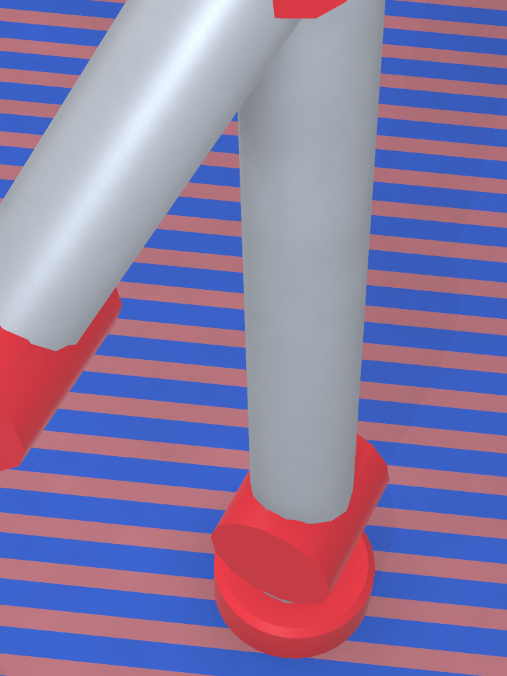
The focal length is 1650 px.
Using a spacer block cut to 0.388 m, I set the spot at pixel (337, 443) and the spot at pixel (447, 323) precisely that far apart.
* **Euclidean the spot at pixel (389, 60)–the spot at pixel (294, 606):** 0.589 m.
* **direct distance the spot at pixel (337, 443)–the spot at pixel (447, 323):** 0.388 m.
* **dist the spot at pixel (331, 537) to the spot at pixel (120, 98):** 0.449 m.
